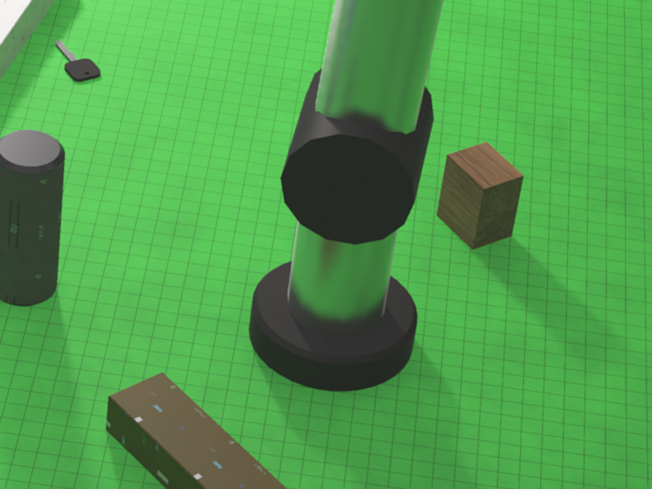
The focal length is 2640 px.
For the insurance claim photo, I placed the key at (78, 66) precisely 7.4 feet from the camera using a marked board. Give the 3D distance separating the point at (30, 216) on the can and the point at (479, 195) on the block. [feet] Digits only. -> 1.2
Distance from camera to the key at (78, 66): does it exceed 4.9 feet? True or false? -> True.
